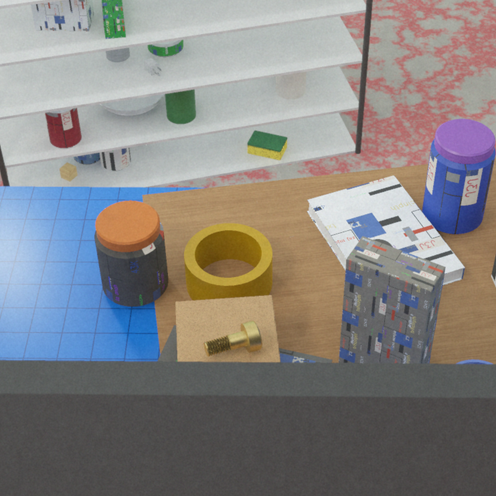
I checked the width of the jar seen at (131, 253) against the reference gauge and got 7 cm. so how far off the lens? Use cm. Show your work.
Physical size ≈ 7.0 cm (from the question)
Opposite edges: (97, 259), (165, 248)
Apparent size = √((165 - 97)² + (259 - 248)²) = 69 px
Focal length ≈ 1040 px
Depth = focal length × physical size / apparent size = 1040 × 7.0 / 69 = 105.5 cm
